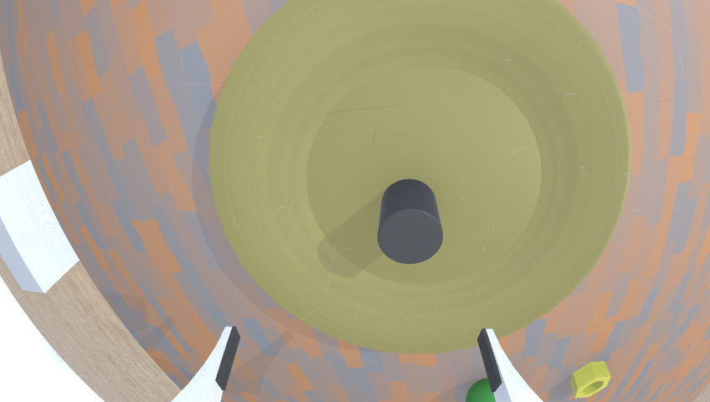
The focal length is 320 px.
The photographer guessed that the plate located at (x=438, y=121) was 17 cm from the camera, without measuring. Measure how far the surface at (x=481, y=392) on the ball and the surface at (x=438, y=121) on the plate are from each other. 23 cm.
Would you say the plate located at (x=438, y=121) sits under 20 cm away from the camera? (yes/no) Yes.
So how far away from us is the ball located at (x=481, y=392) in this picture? 23 cm.
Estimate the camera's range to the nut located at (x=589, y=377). 22 cm.
